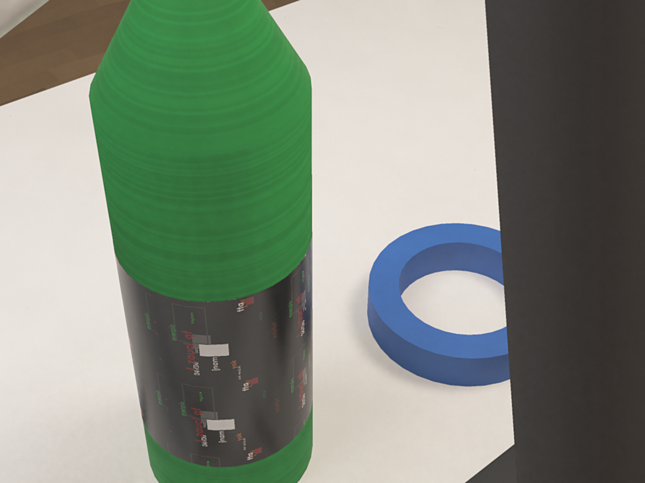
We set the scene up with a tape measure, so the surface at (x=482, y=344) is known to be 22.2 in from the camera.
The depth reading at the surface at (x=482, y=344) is 22.2 in.
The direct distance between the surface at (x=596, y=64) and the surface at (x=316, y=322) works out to 17 in.
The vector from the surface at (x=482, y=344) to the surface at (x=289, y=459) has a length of 4.7 in.
